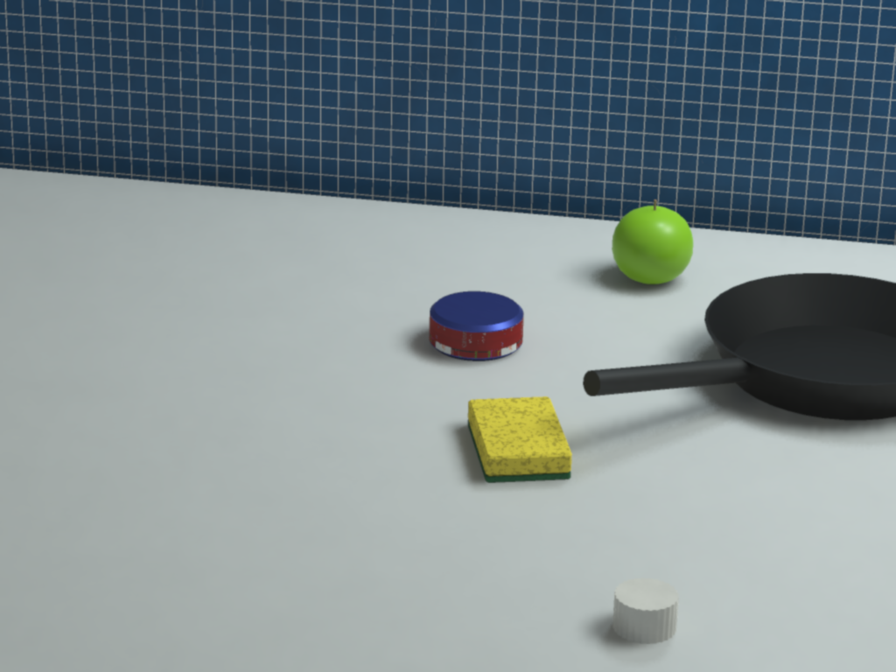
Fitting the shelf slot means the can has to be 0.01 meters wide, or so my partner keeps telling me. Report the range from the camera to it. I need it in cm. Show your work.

Actual span: about 8.3 cm
Edge pixels: (430, 324), (522, 328)
Apparent span = sqrt((522 - 430)^2 + (328 - 324)^2) = 92 px
Focal length: about 2540 px
Depth = focal length * actual span / apparent span = 2540 * 8.3 / 92 = 229.2 cm
